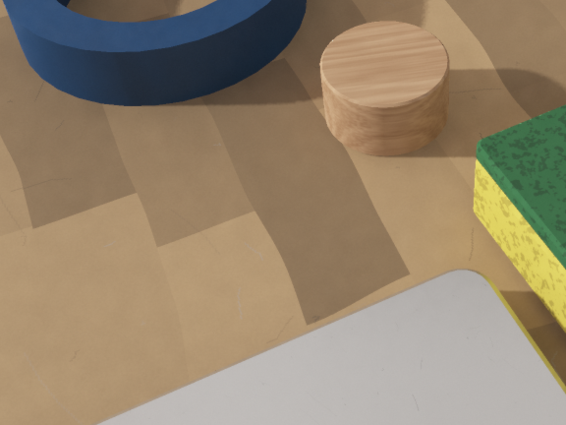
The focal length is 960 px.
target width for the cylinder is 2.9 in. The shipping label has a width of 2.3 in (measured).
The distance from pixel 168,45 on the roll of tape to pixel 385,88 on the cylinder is 2.9 in.
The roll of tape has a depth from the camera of 12.1 in.
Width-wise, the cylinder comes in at 1.5 in.
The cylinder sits 11.5 in from the camera.
